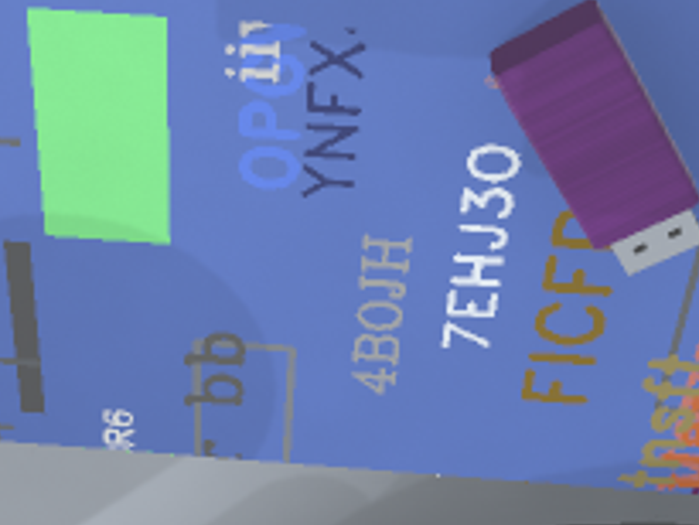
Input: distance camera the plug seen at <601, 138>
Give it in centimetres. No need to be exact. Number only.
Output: 20
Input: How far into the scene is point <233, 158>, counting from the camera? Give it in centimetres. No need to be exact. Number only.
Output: 22
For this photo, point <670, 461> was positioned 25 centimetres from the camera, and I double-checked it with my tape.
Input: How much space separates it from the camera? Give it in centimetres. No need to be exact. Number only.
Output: 25
